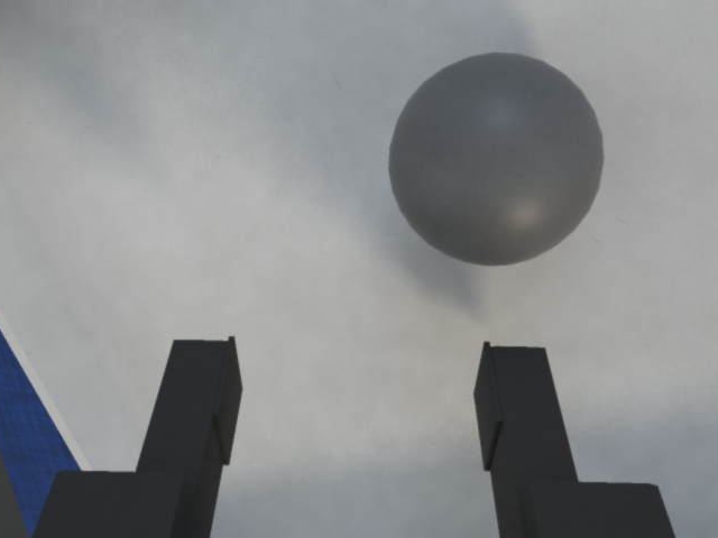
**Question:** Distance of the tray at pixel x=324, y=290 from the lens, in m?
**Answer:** 0.178 meters, roughly.

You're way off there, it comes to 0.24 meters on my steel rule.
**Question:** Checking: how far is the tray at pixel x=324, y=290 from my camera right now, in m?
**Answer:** I'll go with the given 0.24 meters.

